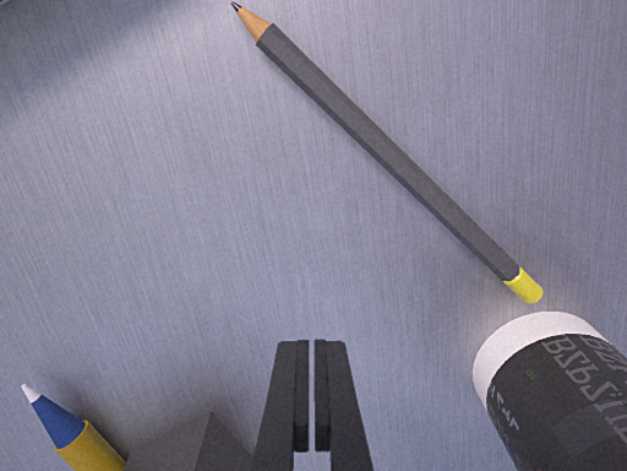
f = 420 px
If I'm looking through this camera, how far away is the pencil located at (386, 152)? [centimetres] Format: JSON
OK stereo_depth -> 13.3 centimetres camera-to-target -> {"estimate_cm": 13.3}
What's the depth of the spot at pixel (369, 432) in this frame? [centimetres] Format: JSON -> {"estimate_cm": 18.7}
